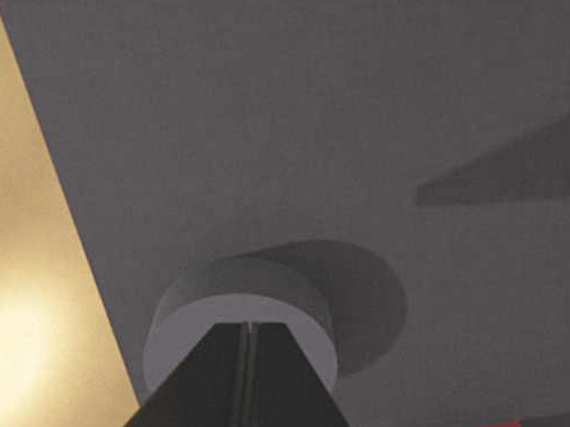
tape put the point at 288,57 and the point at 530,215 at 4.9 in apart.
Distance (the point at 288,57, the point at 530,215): 4.9 in
